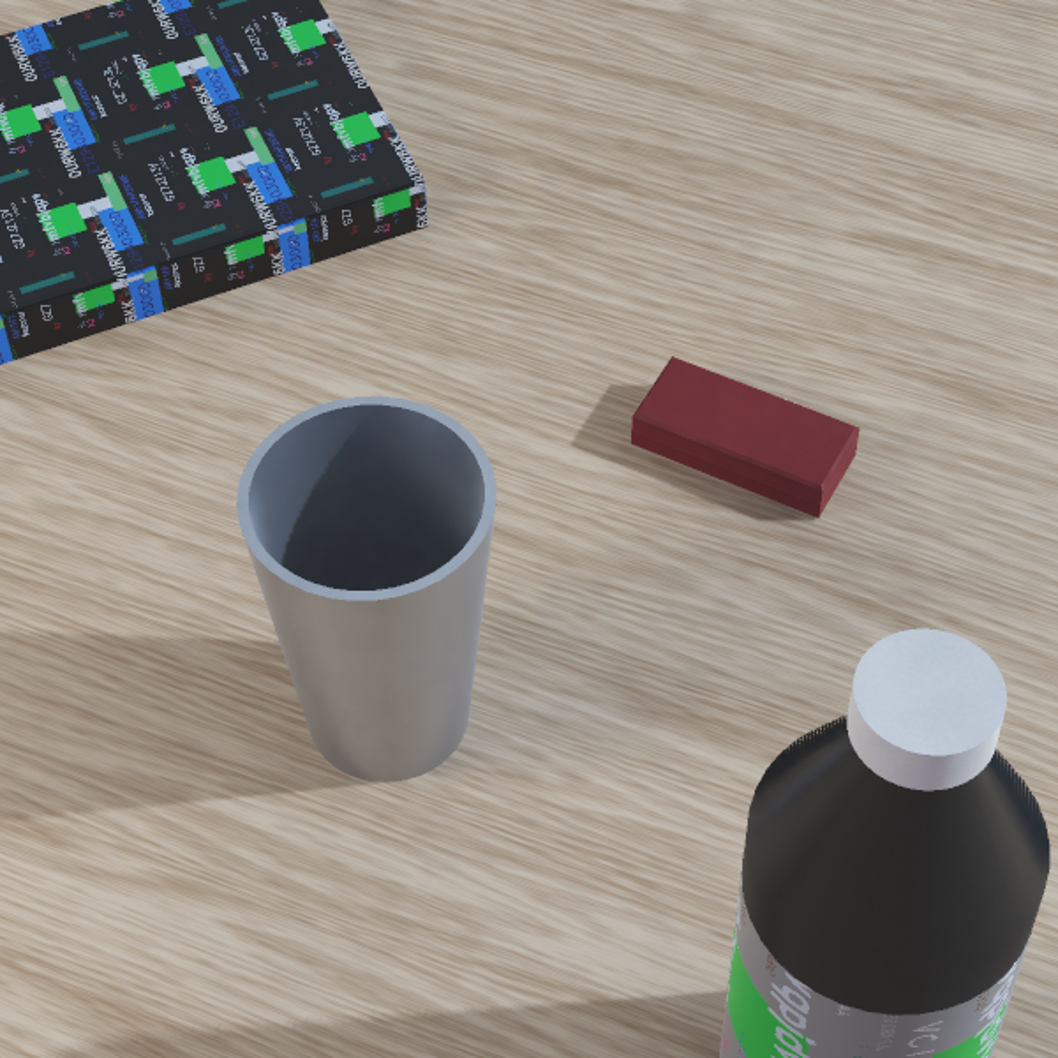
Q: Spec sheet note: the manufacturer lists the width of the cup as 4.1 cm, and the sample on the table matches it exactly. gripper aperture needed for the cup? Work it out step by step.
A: Real span ≈ 4.1 cm (from the question)
Answer: 4.1 cm
